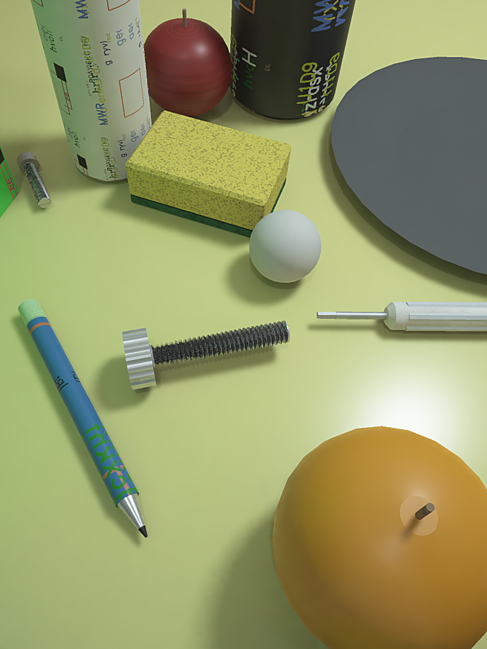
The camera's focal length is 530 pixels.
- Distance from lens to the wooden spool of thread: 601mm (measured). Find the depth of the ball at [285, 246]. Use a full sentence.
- The camera sees the ball at [285, 246] at a depth of 276mm.
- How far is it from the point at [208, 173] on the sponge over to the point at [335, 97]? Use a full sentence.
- In the real scene, the point at [208, 173] on the sponge and the point at [335, 97] are separated by 158mm, point to point.
